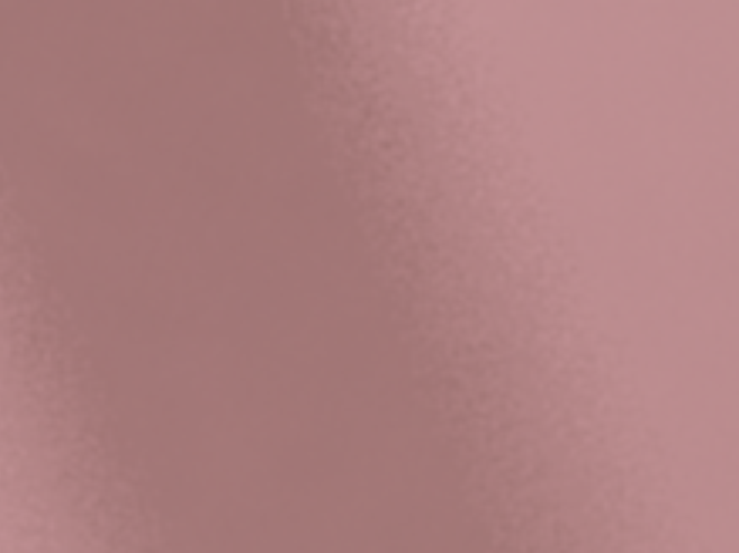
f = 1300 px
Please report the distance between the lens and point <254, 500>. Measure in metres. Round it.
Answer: 0.24
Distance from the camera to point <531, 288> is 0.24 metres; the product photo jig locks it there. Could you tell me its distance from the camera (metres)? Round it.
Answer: 0.24
